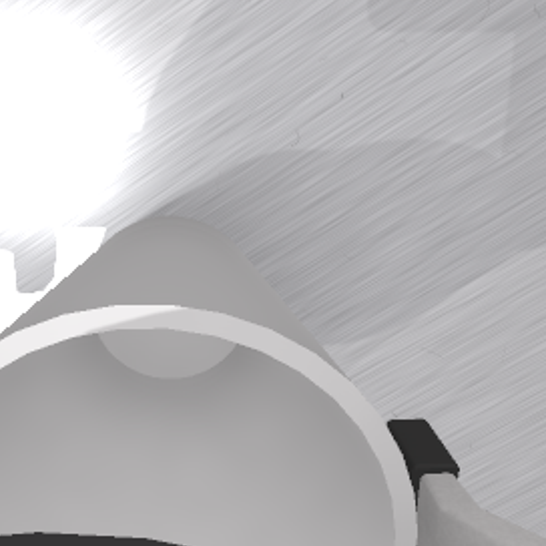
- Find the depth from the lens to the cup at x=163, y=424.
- 6.7 in
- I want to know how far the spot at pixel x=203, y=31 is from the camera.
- 6.8 in
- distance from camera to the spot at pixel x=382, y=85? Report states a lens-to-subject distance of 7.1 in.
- 7.1 in
